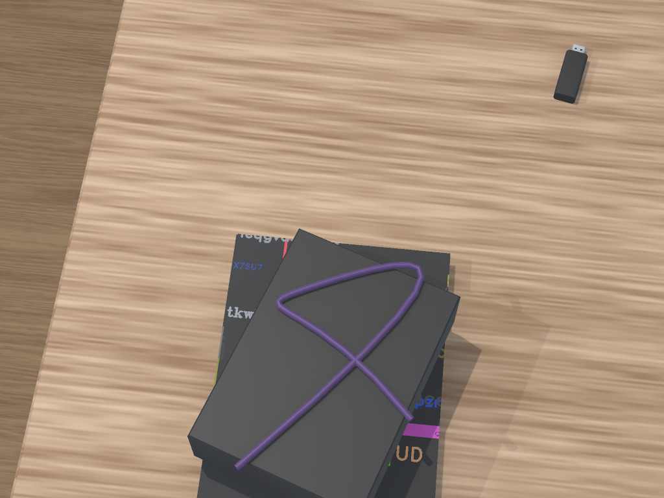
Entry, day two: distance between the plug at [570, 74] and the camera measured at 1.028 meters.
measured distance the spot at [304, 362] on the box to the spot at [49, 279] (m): 1.281
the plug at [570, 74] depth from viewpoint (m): 1.028
